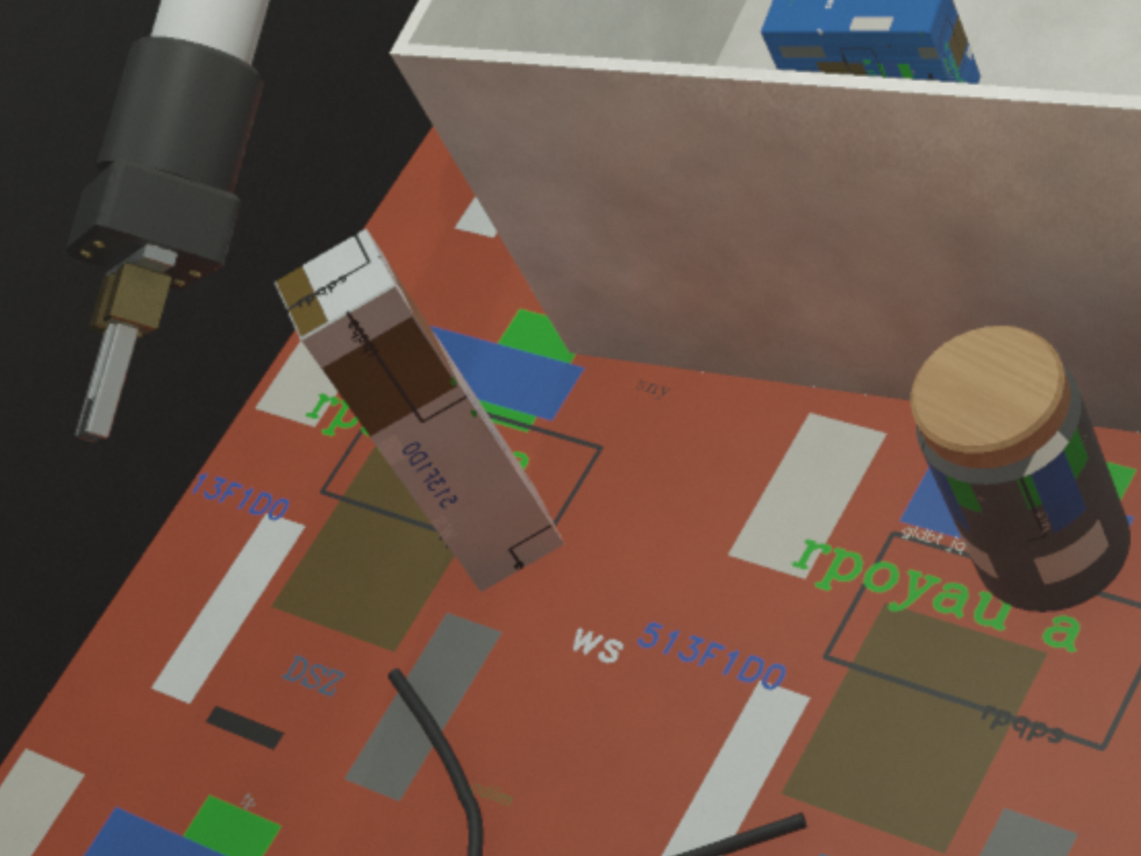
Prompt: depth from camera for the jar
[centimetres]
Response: 105.9 centimetres

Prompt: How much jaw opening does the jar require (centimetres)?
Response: 6.4 centimetres

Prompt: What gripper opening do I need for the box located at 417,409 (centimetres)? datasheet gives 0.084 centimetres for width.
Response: About 4.7 centimetres, going by the photo. Is 0.084 centimetres a typo?

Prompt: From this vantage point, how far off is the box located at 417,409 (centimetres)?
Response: 116.7 centimetres

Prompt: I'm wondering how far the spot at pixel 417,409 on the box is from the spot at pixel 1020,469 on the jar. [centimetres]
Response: 26.3 centimetres

